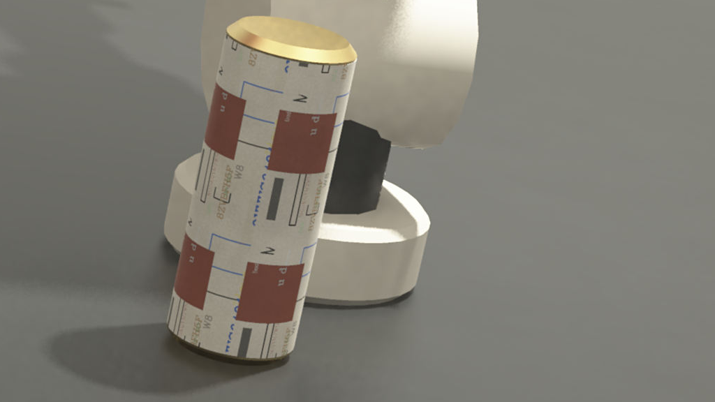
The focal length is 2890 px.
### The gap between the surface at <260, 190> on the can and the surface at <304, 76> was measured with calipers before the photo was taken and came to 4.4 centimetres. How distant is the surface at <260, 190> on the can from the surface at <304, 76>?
4.4 centimetres

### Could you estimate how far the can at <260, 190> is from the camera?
around 101.8 centimetres

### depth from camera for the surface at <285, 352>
around 104.8 centimetres

